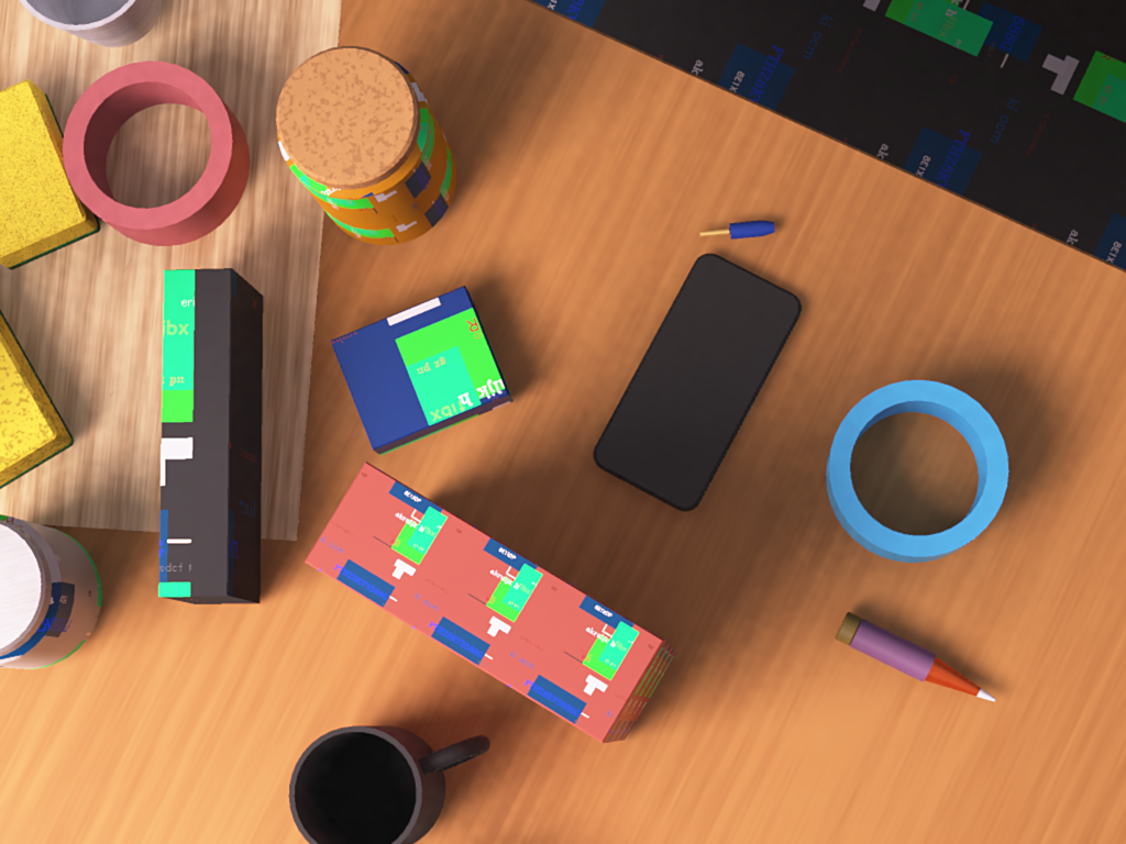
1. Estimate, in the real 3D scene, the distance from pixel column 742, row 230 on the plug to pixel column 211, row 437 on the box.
0.33 m.
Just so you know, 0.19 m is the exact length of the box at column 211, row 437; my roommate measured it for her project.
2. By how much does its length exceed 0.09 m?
0.1 m.
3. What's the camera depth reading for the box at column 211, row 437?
1.29 m.
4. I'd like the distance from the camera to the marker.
1.31 m.
